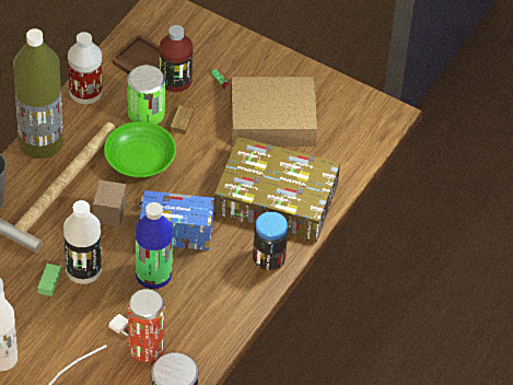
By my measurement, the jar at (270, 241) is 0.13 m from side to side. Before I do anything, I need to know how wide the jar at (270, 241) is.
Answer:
0.13 m
